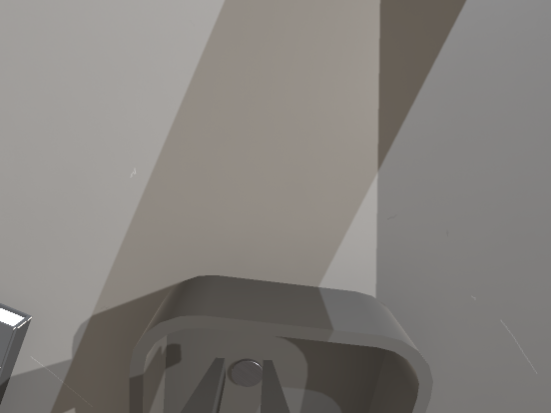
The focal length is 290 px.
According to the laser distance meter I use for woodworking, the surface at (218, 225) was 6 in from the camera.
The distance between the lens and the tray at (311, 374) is 7 in.
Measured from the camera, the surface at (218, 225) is 6 in away.
